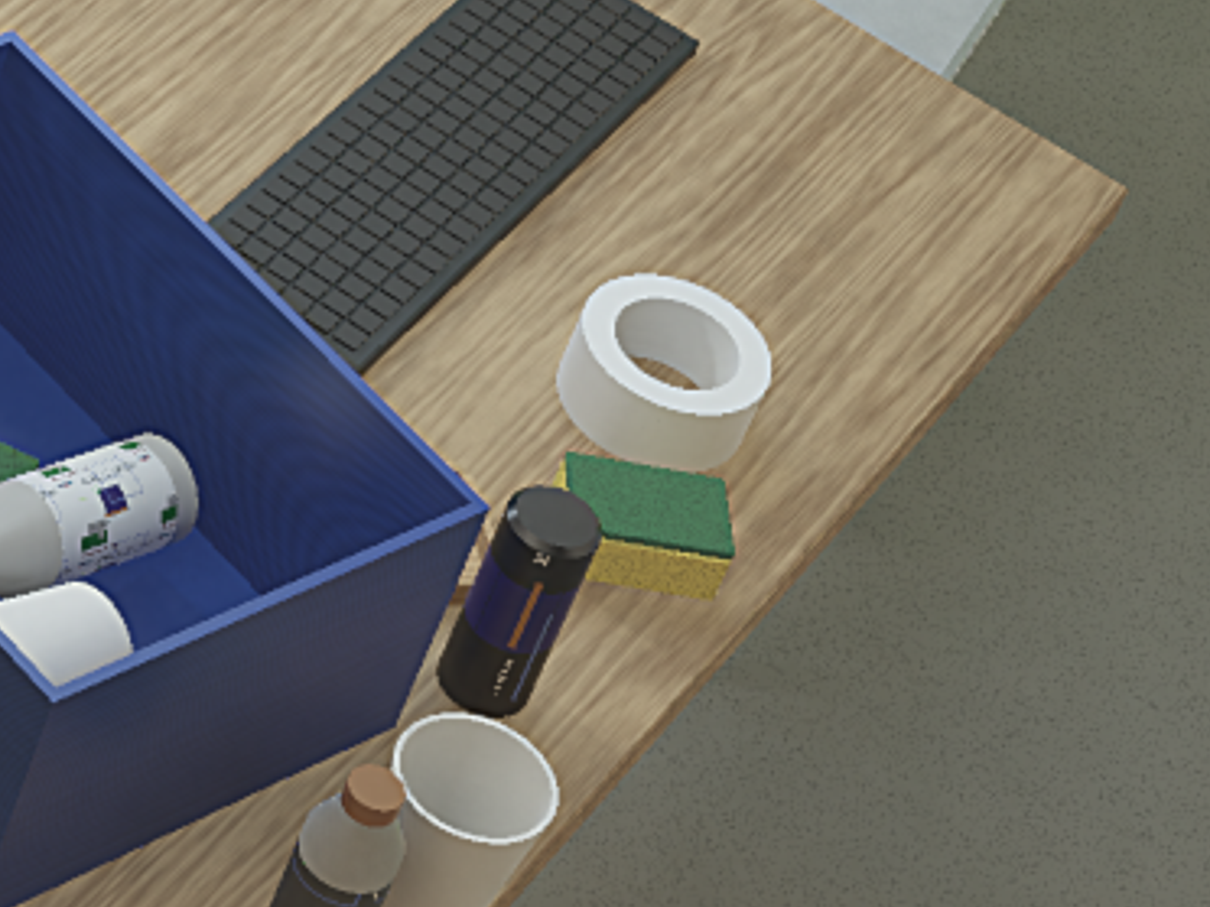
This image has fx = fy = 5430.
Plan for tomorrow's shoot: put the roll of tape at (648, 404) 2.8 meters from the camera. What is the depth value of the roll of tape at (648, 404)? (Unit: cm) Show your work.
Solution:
Physical size ~ 11.2 cm
Edges: (573, 332), (753, 415)
Size in the image = sqrt((753 - 573)**2 + (415 - 332)**2) = 198 px
Depth = focal length * physical size / size in the image = 5430 * 11.2 / 198 = 307.2 cm
